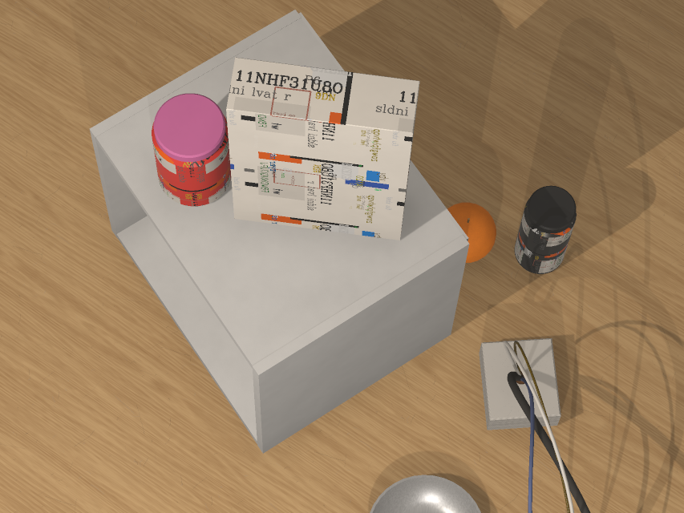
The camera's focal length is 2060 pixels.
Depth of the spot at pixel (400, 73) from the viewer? 2.76 m.
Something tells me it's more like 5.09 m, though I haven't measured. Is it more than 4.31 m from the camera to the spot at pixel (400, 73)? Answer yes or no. No.
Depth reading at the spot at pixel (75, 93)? 2.74 m.
